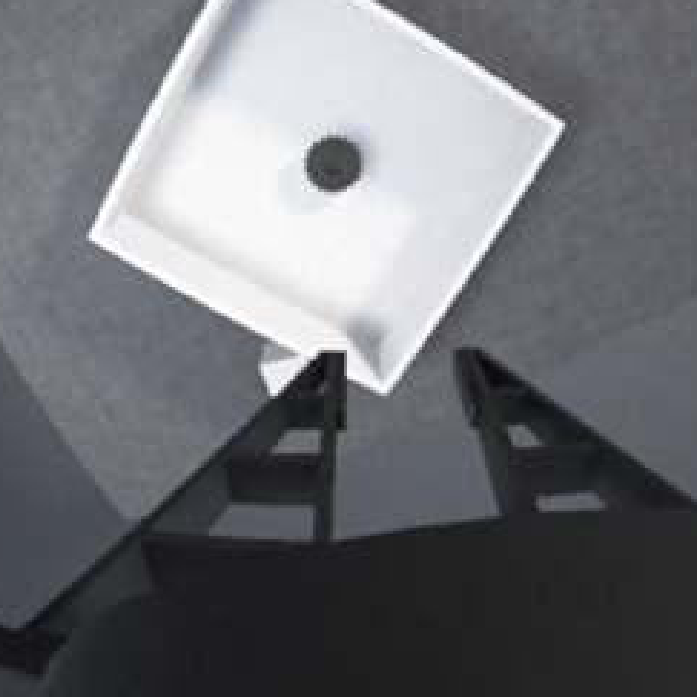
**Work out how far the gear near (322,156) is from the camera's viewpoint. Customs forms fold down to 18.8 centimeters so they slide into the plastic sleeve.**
32 centimeters

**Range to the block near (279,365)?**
36.3 centimeters

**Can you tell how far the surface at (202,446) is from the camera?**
42.4 centimeters

